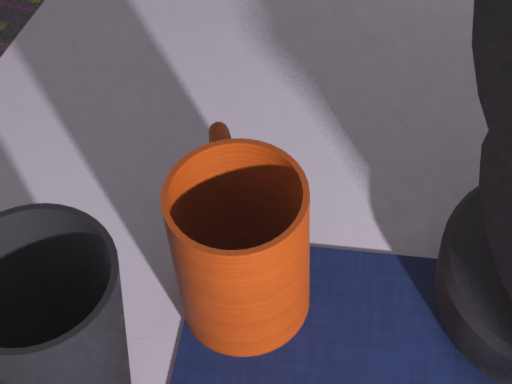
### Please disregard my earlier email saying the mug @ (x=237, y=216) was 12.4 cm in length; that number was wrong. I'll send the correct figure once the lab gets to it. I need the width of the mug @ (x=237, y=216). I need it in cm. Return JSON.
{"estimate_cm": 6.4}

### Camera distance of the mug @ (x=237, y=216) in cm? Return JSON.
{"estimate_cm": 47}

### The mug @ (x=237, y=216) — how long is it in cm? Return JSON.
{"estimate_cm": 11.1}

